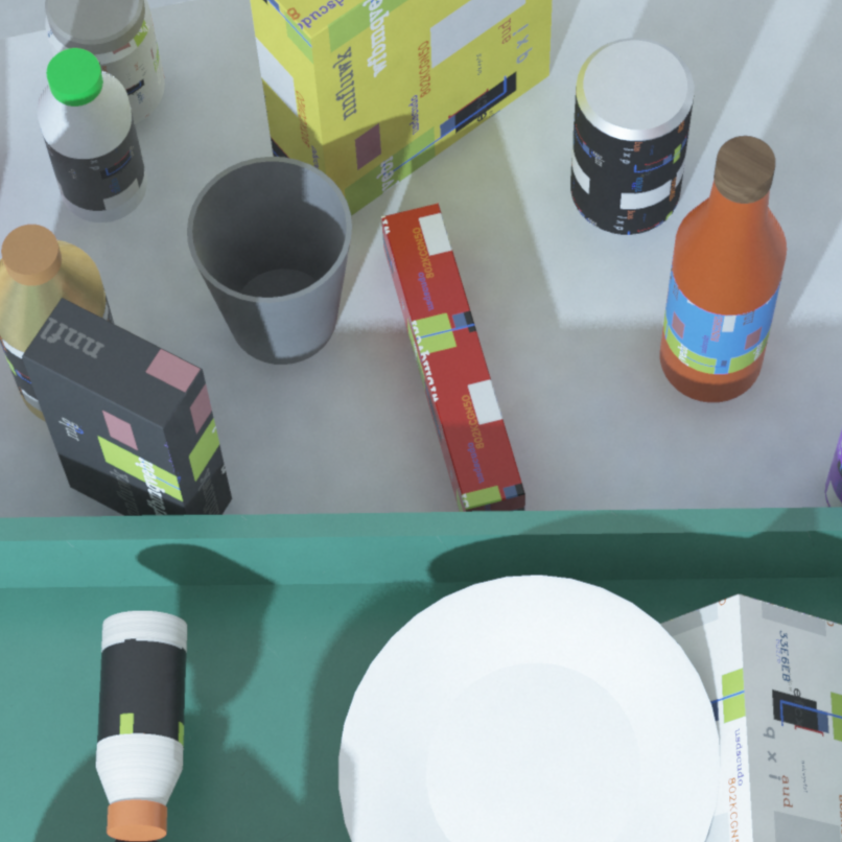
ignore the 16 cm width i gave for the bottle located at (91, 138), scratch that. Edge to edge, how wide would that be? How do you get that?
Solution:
Depth ≈ 152.8 cm
Edge pixels: (45, 147), (134, 123)
Apparent size = √((134 - 45)² + (147 - 123)²) = 92 px
Focal length ≈ 2690 px
Real size = depth · apparent size / focal length = 152.8 · 92 / 2690 = 5.2 cm
